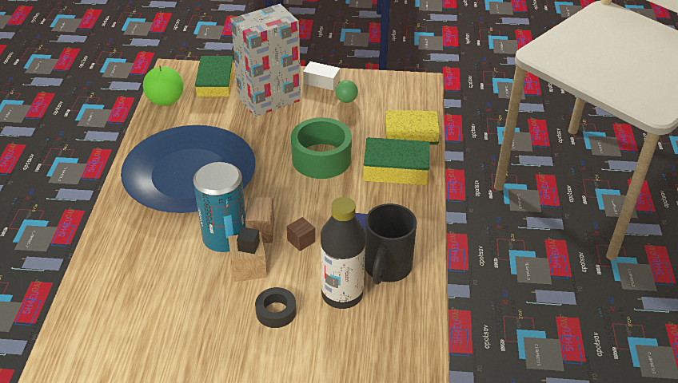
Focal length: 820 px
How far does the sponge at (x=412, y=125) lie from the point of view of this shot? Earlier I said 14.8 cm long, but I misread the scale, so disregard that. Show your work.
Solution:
Physical span ≈ 8.9 cm
Edge pixels: (385, 126), (439, 128)
Apparent span = sqrt((439 - 385)^2 + (128 - 126)^2) = 54 px
Depth = focal length * physical span / apparent span = 820 * 8.9 / 54 = 135.1 cm
